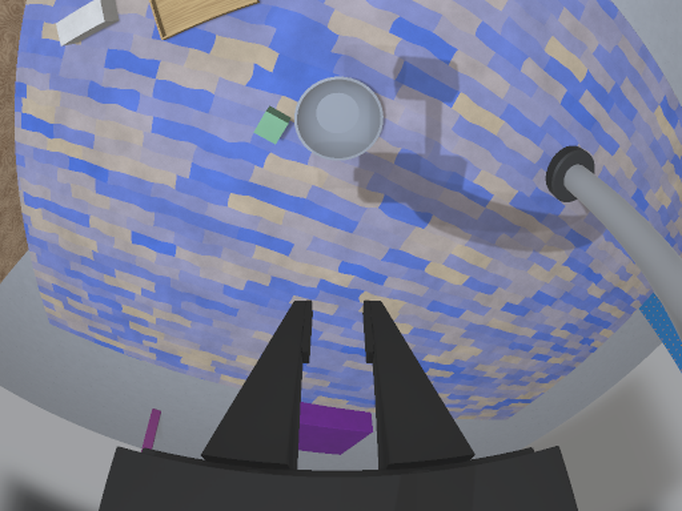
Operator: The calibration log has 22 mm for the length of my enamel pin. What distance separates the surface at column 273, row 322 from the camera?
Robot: I'd say 582 mm.
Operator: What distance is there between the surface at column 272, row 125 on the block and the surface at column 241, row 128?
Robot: Roughly 52 mm in a straight line.
